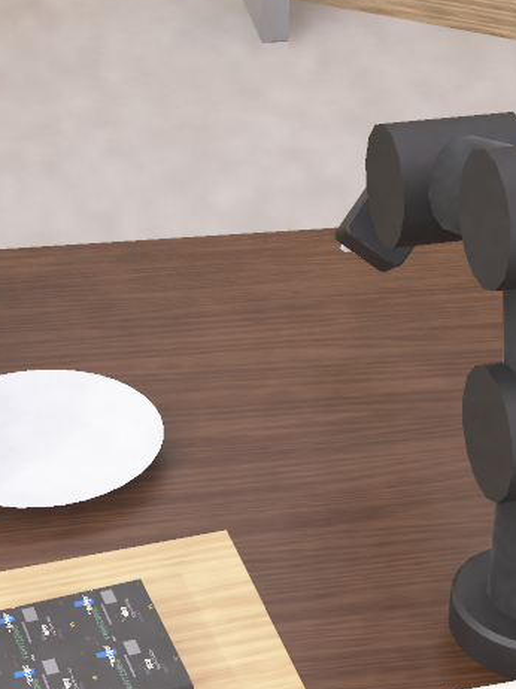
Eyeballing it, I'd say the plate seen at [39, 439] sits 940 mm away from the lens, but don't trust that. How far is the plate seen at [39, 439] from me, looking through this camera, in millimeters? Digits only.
1454
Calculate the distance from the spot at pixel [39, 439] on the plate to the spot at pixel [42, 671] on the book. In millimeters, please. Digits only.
317
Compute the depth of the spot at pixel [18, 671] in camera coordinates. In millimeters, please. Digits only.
1176
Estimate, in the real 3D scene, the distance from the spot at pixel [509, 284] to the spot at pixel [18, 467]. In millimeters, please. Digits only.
510
